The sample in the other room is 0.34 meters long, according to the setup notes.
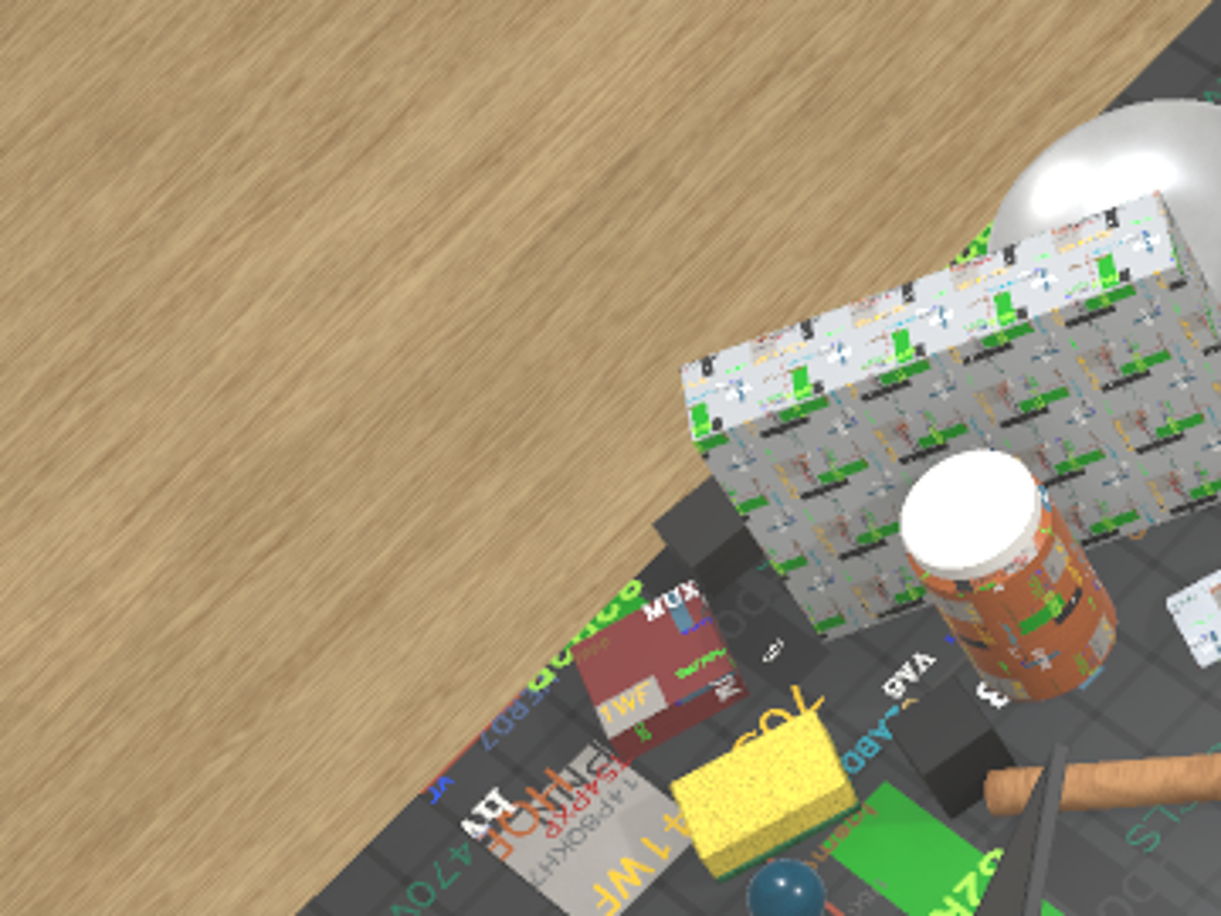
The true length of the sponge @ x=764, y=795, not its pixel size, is 0.09 meters.
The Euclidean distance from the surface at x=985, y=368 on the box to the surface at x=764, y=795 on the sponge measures 0.27 meters.
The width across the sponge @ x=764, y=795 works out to 0.06 meters.
